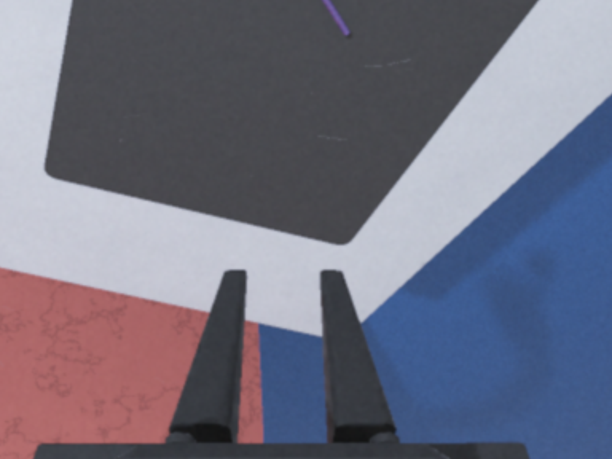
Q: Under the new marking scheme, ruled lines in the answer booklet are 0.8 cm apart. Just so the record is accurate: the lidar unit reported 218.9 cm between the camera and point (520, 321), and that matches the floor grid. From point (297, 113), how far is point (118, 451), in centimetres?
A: 28.3
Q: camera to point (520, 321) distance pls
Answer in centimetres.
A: 218.9
